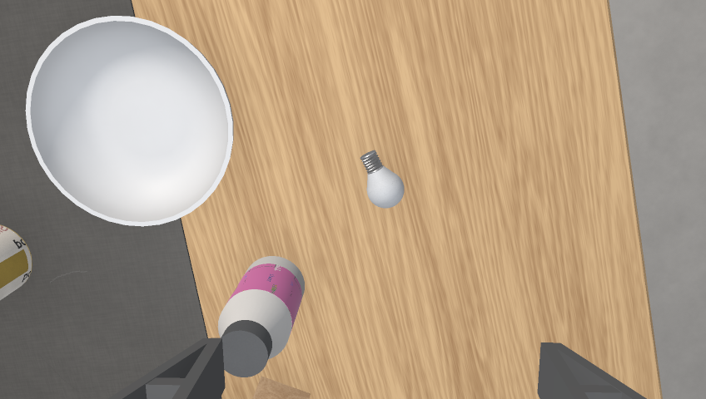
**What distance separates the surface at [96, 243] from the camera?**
430 millimetres.

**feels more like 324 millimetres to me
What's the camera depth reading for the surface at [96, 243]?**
Its depth is about 430 millimetres.

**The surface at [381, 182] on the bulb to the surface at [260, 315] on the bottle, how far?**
~113 millimetres

